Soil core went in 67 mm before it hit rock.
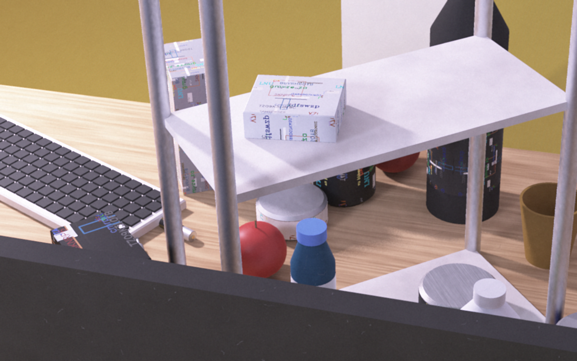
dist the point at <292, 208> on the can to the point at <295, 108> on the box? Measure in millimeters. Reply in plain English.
Straight-line distance, the point at <292, 208> on the can to the point at <295, 108> on the box: 366 mm.

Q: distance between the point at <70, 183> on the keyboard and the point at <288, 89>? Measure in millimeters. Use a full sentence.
The segment joining the point at <70, 183> on the keyboard and the point at <288, 89> has a length of 515 mm.

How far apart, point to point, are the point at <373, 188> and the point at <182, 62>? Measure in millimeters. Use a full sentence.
A string stretched from the point at <373, 188> to the point at <182, 62> would measure 279 mm.

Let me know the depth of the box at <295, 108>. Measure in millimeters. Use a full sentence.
The box at <295, 108> sits 1113 mm from the camera.

